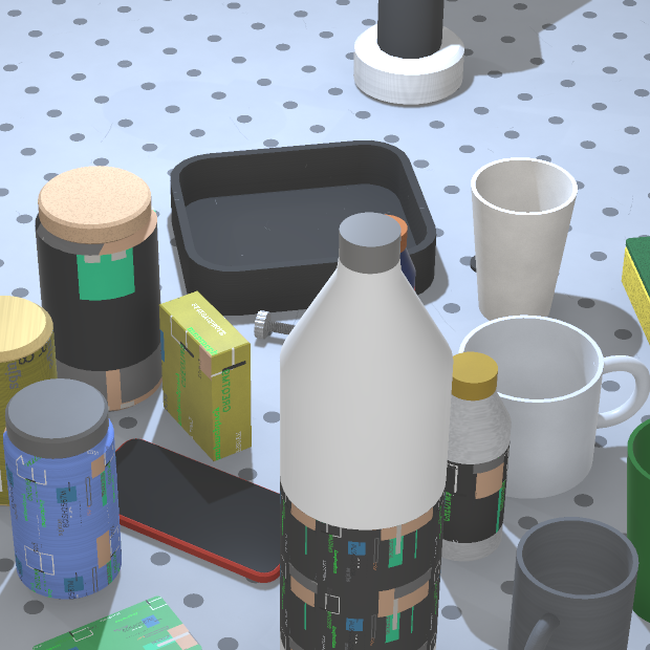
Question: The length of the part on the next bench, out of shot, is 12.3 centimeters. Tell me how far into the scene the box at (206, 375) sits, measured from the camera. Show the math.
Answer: True size ~ 10.4 cm
Edge pixels: (203, 296), (210, 458)
Size in the image = sqrt((210 - 203)**2 + (458 - 296)**2) = 162 px
Focal length ~ 2160 px
Distance from the camera = focal length * true size / size in the image = 2160 * 10.4 / 162 = 138.7 cm
